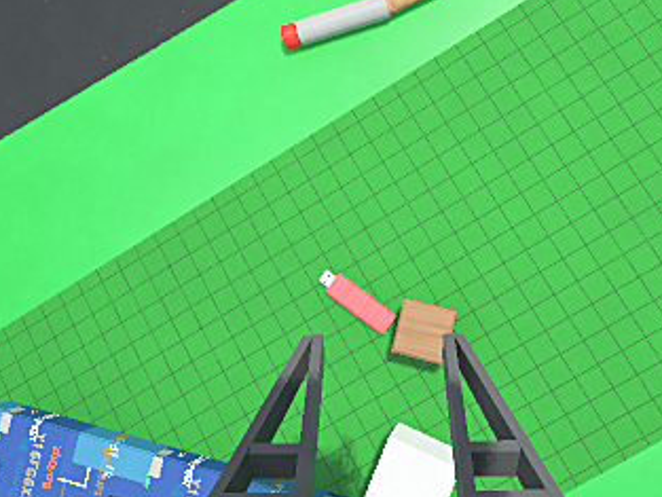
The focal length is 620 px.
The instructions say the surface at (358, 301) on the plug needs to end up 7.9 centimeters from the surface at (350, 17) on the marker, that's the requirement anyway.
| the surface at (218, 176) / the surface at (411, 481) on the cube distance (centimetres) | 20 |
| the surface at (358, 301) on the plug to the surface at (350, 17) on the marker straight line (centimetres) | 15.9 |
